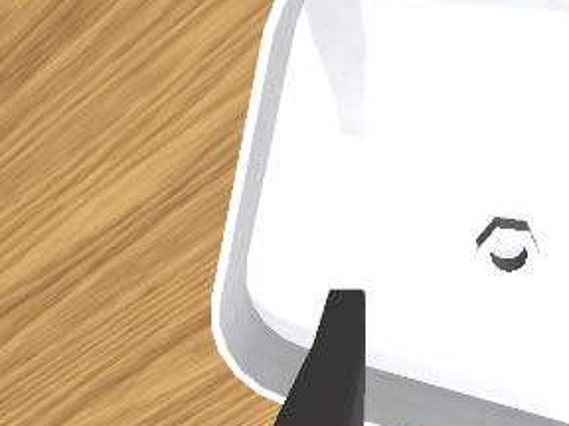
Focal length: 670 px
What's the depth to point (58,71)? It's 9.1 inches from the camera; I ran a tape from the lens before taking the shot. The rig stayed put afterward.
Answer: 9.1 inches
